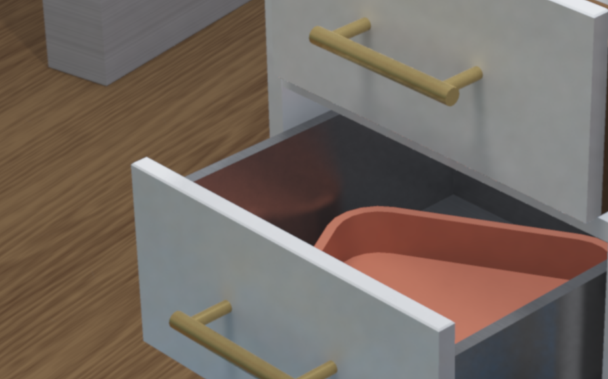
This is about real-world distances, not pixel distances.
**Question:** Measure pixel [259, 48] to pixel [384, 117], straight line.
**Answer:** 2.21 meters.

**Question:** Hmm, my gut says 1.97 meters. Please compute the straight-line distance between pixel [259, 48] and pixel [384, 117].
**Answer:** 2.21 meters.

